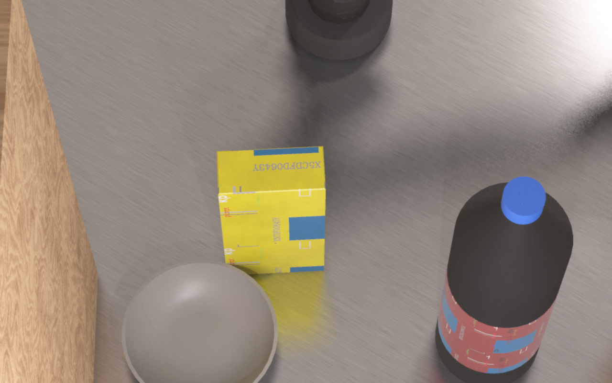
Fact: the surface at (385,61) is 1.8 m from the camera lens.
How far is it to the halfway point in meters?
That comes to 0.9 m.

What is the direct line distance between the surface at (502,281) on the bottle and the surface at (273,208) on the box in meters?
Straight line: 0.22 m.

